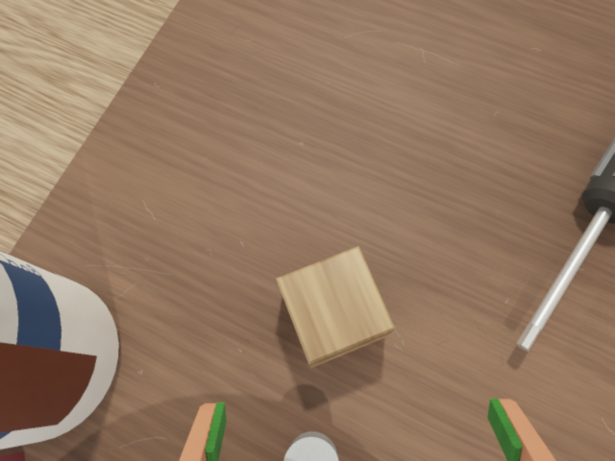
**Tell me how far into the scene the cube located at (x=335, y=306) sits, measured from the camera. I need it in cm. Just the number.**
18.6

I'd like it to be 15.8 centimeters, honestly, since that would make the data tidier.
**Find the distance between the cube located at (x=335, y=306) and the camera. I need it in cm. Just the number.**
18.6

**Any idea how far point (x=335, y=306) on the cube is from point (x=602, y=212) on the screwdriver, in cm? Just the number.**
12.1

